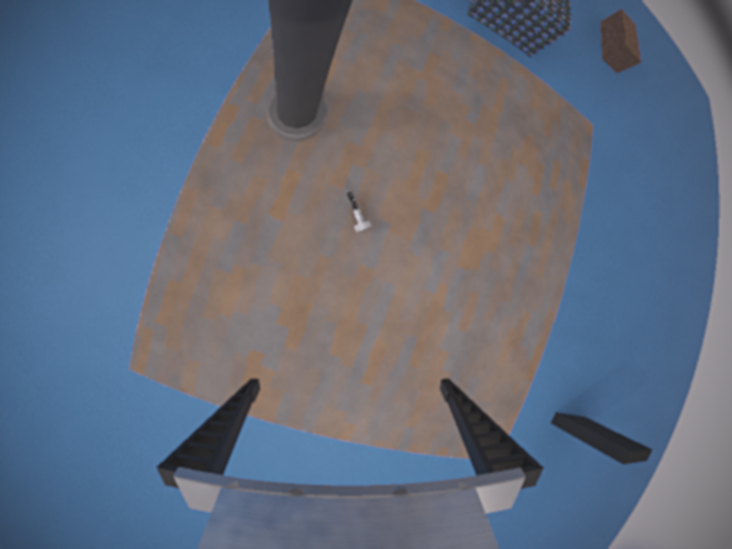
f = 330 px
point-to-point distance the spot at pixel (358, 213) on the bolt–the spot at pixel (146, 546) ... 2.13 m
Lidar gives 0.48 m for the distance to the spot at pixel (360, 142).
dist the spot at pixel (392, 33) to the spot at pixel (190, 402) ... 1.42 m
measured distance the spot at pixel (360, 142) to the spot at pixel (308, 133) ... 0.09 m
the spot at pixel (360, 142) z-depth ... 0.48 m
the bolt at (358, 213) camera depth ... 0.47 m
